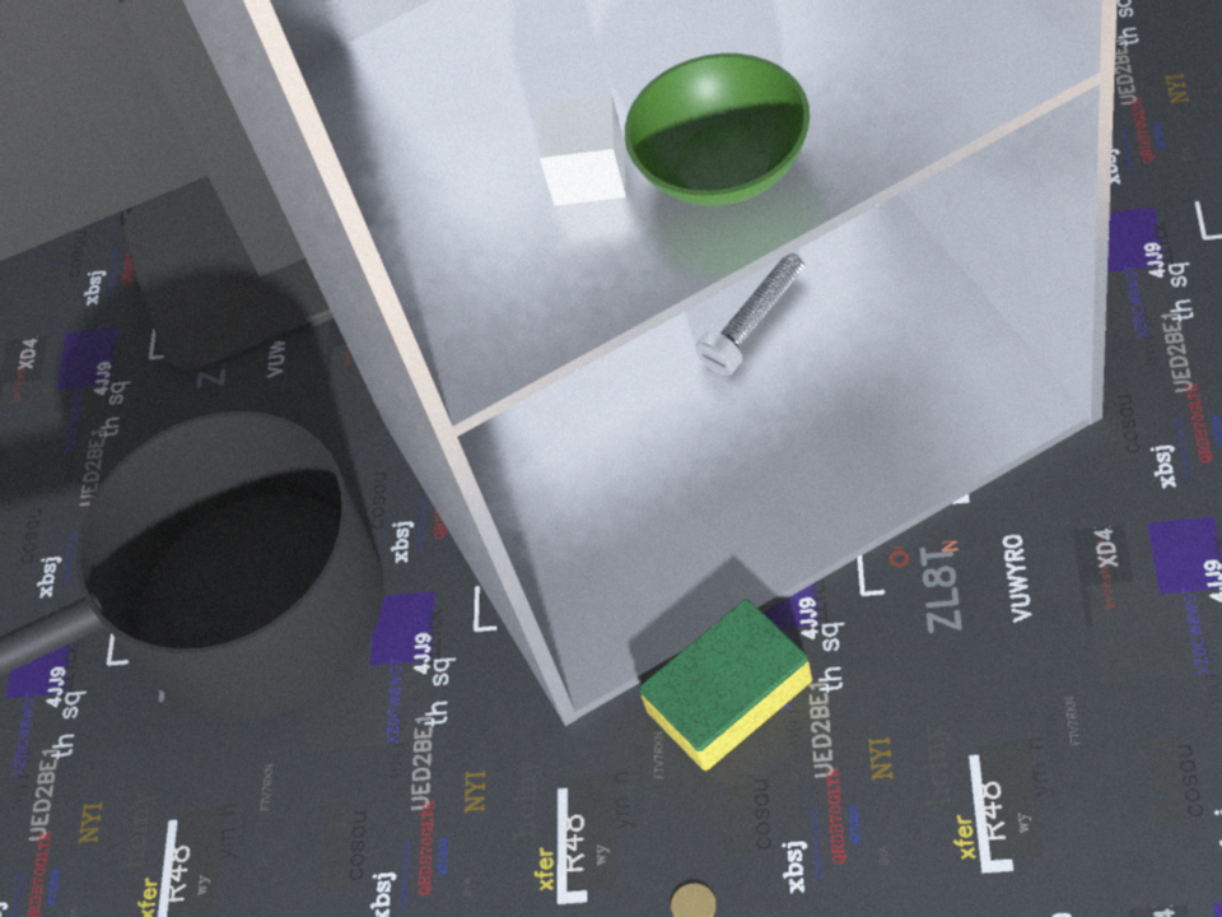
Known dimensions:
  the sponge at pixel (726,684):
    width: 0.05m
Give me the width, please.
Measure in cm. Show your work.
True size = 5.0 cm (from the question)
So the width is 5.0 cm.
